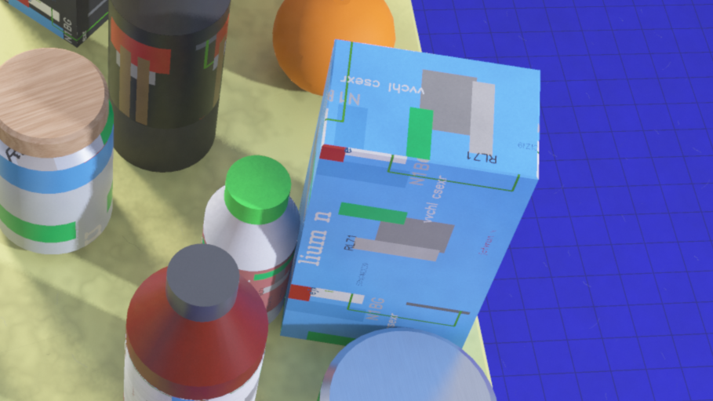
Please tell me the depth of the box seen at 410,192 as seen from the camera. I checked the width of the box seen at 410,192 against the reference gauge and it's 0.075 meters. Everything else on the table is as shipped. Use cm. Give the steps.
Real size ≈ 7.5 cm (your figure)
Edges: (304, 186), (519, 220)
Size in the image = √((519 - 304)² + (220 - 186)²) = 218 px
Focal length ≈ 1430 px
Depth = focal length · real size / size in the image = 1430 · 7.5 / 218 = 49.2 cm
